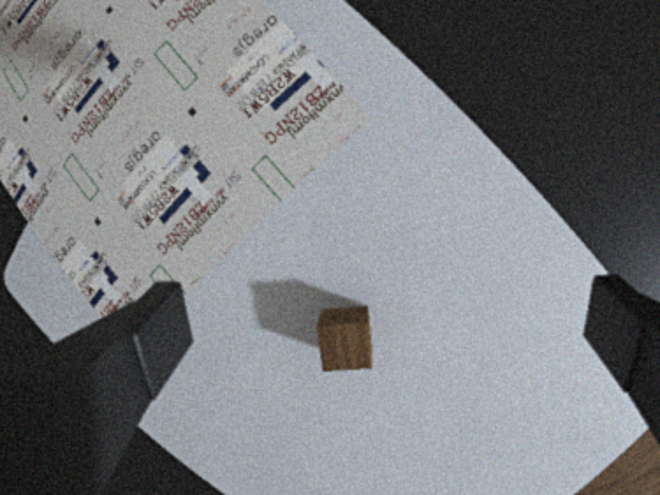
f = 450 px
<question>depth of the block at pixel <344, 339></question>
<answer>23.1 centimeters</answer>
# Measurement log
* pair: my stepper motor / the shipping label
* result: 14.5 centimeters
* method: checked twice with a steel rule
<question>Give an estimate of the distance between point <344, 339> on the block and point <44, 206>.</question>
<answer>21.4 centimeters</answer>
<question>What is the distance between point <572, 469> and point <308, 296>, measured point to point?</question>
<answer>22.8 centimeters</answer>
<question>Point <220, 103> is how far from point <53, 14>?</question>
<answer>14.5 centimeters</answer>
